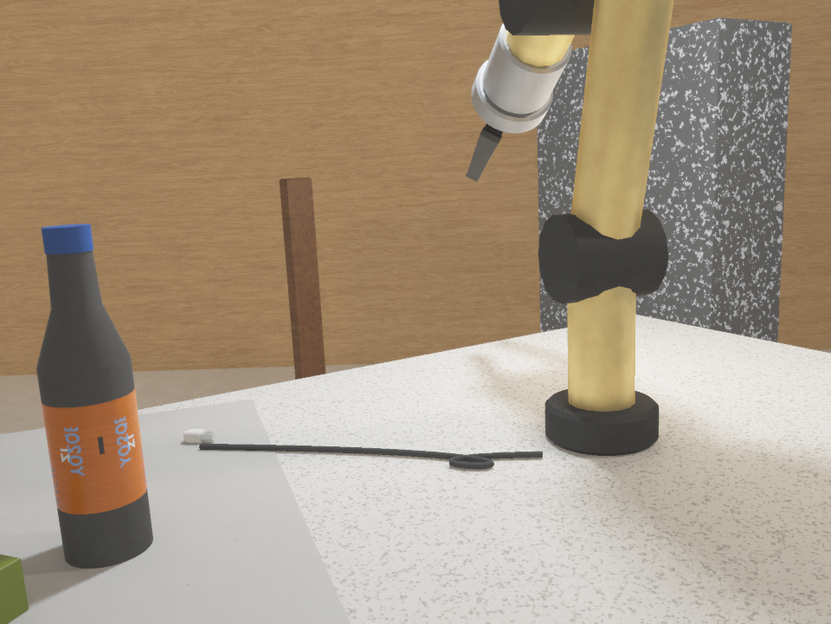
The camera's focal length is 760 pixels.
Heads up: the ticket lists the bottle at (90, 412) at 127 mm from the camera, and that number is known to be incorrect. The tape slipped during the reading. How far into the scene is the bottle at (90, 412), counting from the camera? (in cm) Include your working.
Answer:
Actual size ≈ 23.2 cm
Opposite edges: (65, 225), (109, 565)
Size in the image = √((109 − 65)² + (565 − 225)²) = 343 px
Depth = focal length × actual size ÷ size in the image = 760 × 23.2 ÷ 343 = 51.4 cm
